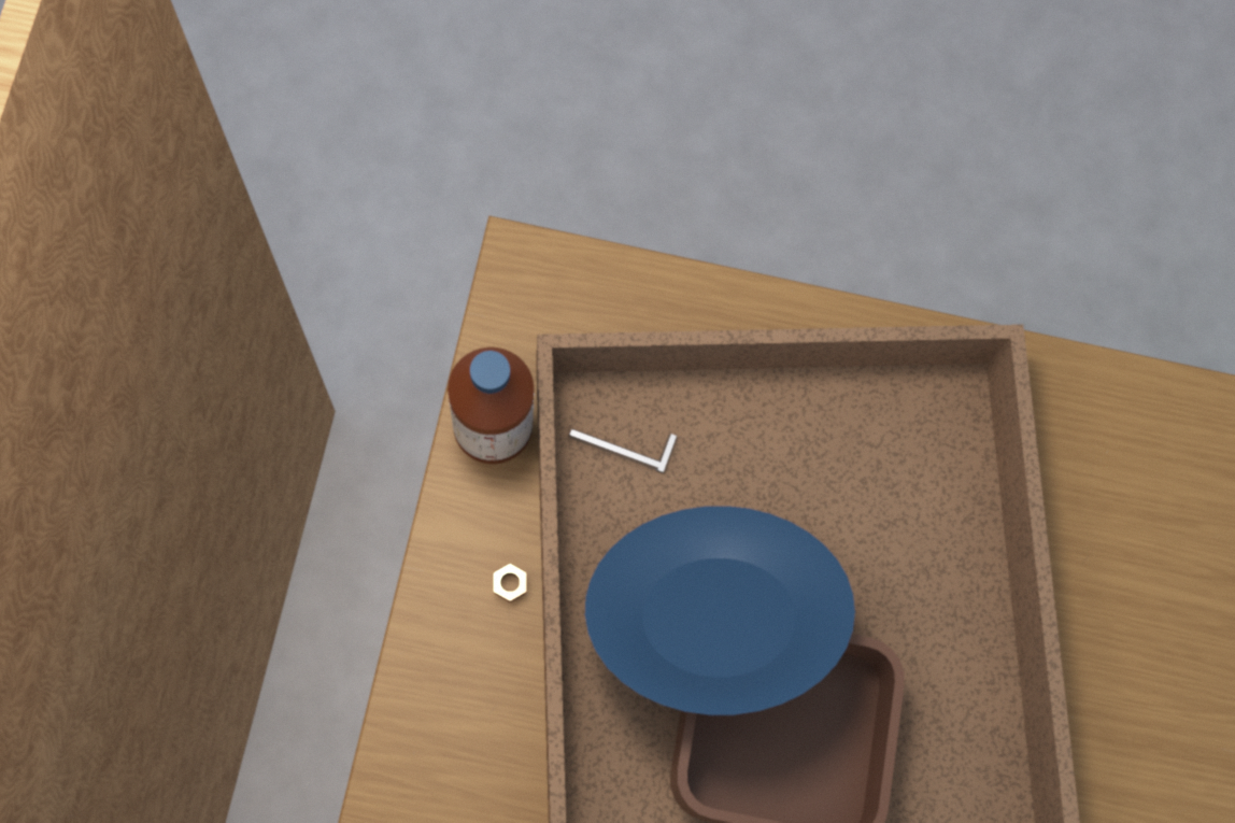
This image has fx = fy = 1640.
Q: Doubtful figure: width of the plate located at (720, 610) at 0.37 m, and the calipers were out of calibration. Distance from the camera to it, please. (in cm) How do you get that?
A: Actual size ≈ 20.7 cm
Opposite edges: (585, 609), (854, 609)
Size in pixels = 854 − 585 = 269 px
Distance from the camera = focal length × actual size ÷ size in pixels = 1640 × 20.7 ÷ 269 = 126.2 cm
